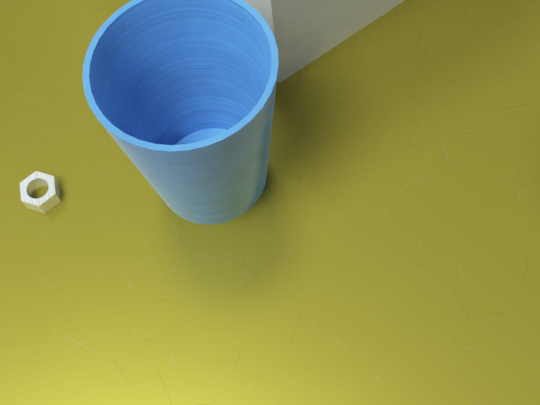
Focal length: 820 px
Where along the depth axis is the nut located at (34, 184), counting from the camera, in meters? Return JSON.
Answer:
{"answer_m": 0.461}
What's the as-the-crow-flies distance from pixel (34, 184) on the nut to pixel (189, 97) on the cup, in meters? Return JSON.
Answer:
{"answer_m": 0.101}
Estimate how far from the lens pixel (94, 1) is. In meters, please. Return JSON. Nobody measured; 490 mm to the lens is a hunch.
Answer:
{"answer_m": 0.519}
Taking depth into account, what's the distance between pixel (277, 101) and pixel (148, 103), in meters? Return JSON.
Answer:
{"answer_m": 0.085}
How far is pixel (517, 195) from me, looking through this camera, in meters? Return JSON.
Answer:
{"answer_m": 0.444}
